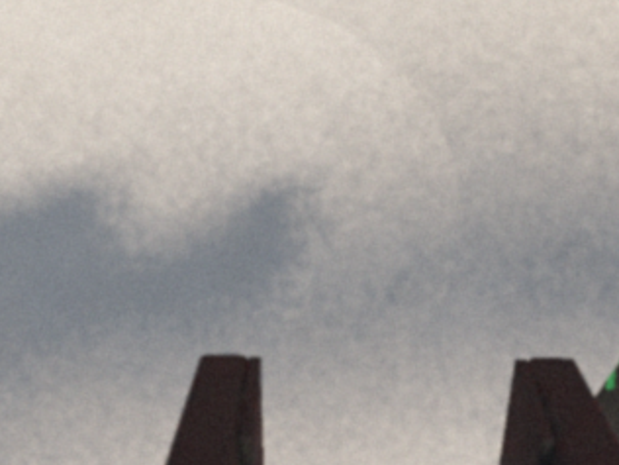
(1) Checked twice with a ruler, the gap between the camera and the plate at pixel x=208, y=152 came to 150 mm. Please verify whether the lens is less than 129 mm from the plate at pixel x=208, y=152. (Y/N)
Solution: N.
